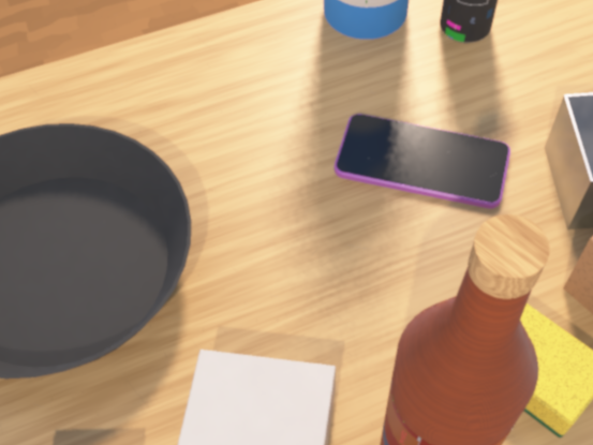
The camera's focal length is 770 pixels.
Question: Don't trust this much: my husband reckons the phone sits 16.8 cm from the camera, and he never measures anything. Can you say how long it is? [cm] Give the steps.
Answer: Distance from the camera ≈ 69.4 cm
Edge pixels: (342, 144), (506, 177)
Size in the image = √((506 - 342)² + (177 - 144)²) = 167 px
Physical size = distance from the camera × size in the image / focal length = 69.4 × 167 / 770 = 15.1 cm
